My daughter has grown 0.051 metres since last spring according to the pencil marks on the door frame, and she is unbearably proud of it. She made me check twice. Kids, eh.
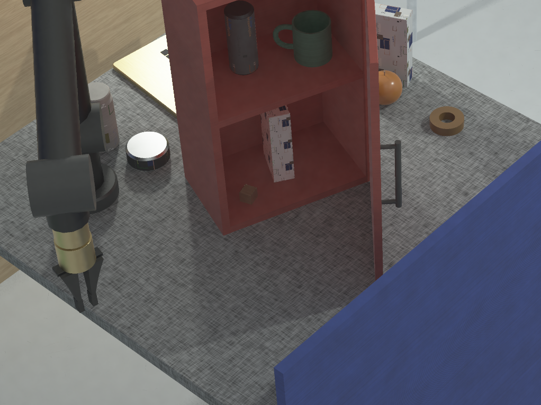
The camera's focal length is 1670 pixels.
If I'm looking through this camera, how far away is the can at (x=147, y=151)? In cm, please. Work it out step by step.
True size ≈ 8.4 cm
Endpoints: (126, 154), (169, 148)
Size in pixels = √((169 − 126)² + (154 − 148)²) = 43 px
Depth = focal length × true size / size in pixels = 1670 × 8.4 / 43 = 326.2 cm
